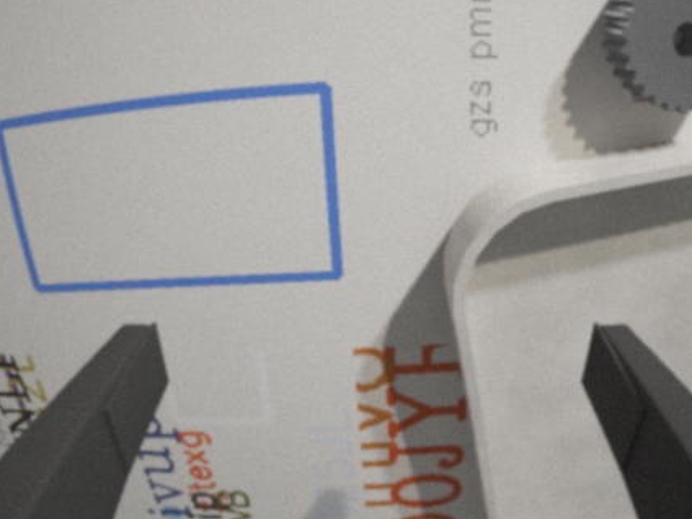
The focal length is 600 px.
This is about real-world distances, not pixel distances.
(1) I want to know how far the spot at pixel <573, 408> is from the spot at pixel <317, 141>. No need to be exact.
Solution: ~0.14 m
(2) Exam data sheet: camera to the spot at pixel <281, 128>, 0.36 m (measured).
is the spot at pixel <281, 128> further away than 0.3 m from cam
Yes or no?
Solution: yes
